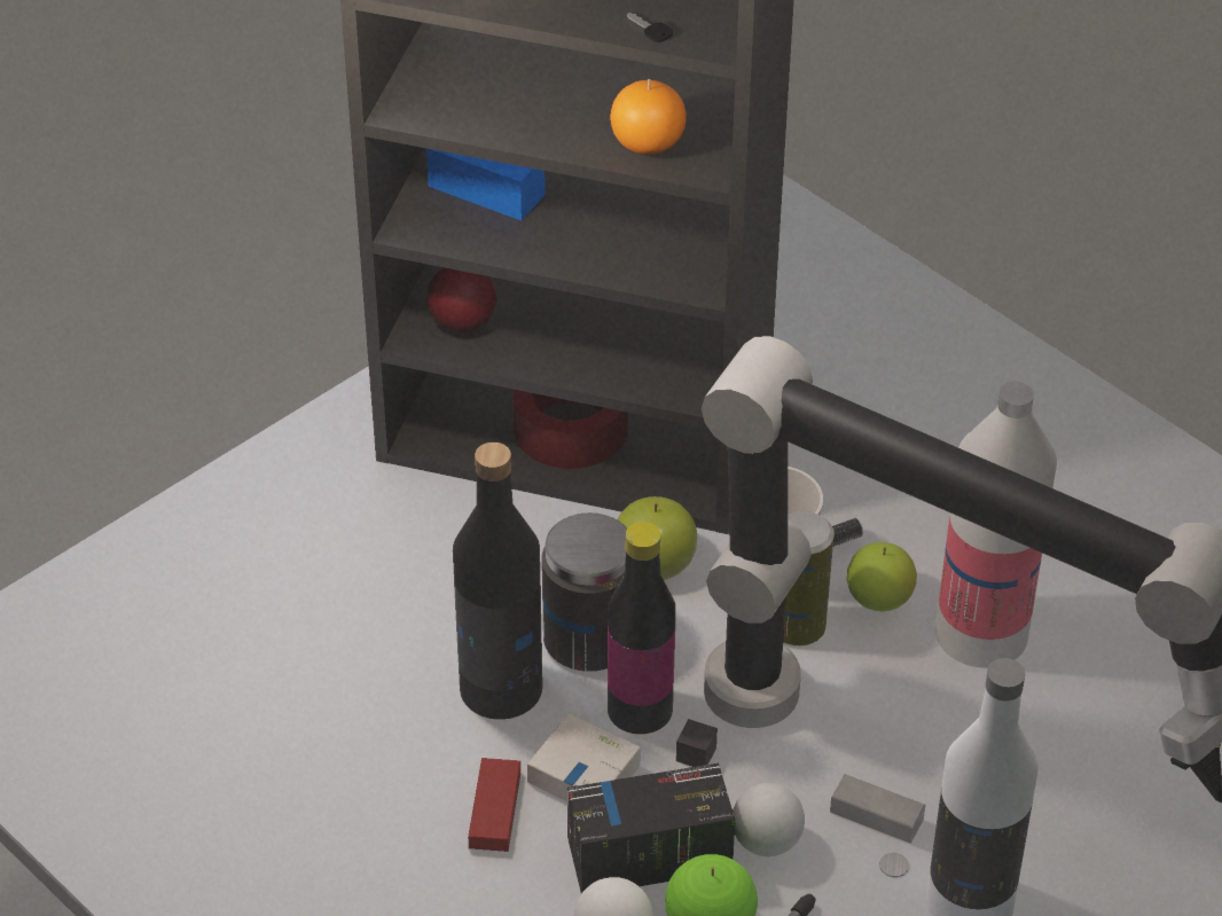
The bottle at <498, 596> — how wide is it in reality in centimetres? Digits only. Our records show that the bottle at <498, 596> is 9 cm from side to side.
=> 9
